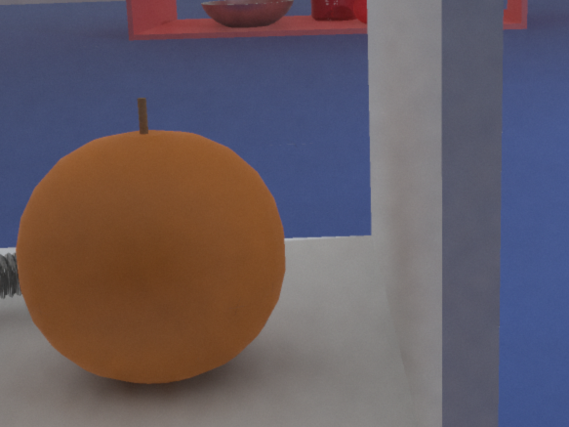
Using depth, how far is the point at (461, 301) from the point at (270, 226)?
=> I get 91 millimetres.
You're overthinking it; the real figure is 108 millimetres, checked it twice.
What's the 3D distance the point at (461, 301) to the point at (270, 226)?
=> From what you told me, 108 millimetres.
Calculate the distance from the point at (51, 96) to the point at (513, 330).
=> Straight line: 863 millimetres.
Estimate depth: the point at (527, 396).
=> That's 388 millimetres.
